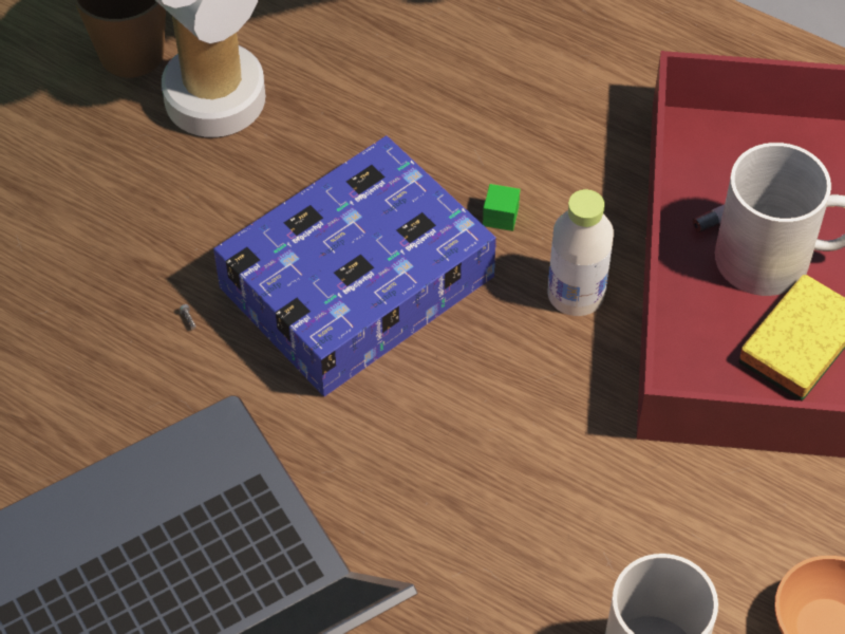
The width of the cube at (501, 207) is 0.03m.
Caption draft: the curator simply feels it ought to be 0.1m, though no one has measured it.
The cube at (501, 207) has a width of 0.03m.
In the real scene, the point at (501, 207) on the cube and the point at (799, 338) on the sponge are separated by 0.29m, point to point.
